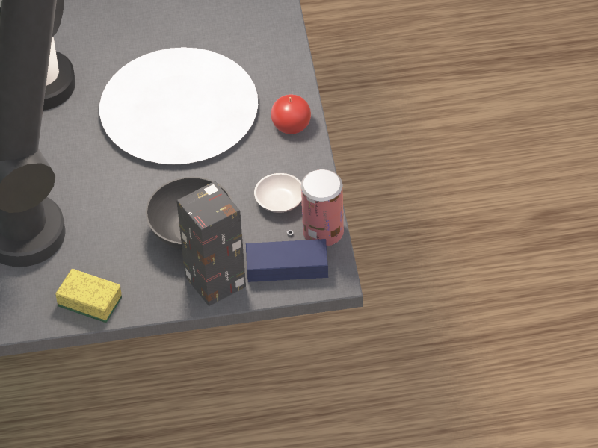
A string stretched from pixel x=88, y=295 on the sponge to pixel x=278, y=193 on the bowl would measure 38 cm.
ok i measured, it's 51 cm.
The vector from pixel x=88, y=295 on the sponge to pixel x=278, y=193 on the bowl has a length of 51 cm.
